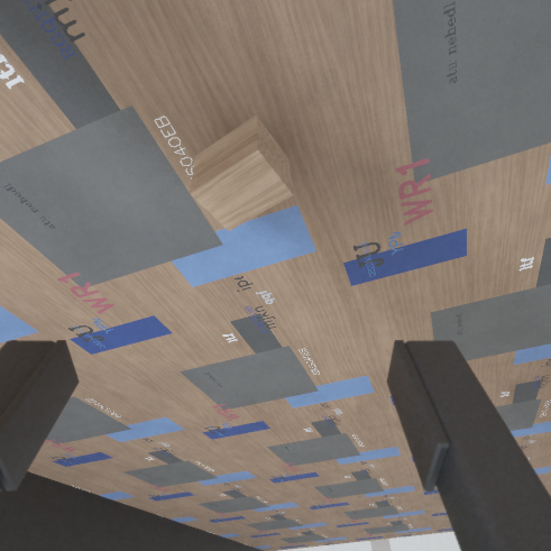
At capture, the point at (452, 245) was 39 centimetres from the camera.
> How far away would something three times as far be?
117 centimetres
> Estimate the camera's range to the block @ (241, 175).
about 26.6 centimetres
